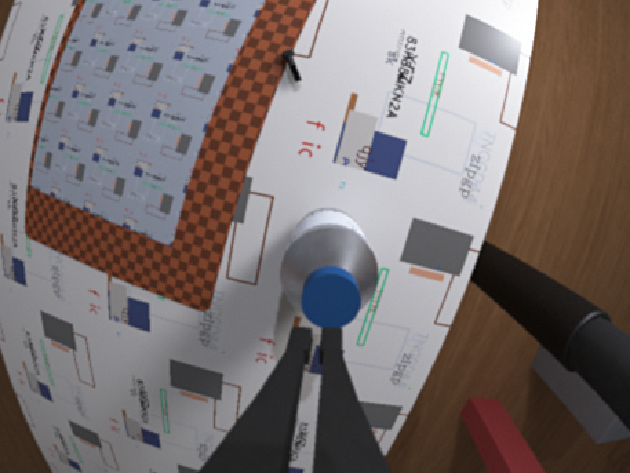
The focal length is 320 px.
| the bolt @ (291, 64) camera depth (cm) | 24 |
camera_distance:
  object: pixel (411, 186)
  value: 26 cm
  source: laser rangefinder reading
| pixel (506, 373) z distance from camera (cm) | 111 |
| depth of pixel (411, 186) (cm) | 26 |
